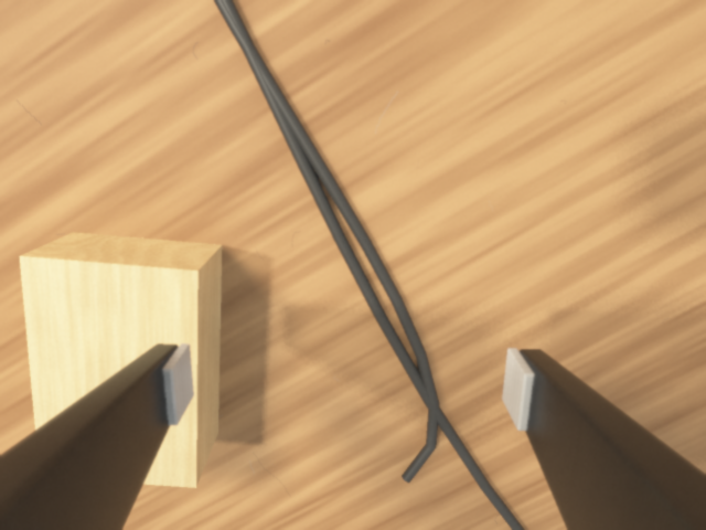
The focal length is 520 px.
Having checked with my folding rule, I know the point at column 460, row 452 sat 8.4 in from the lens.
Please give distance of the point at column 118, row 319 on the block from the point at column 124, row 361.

Straight line: 0.6 in.

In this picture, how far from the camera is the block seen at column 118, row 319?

The camera is 6.5 in from the block seen at column 118, row 319.

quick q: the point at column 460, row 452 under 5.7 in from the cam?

No.

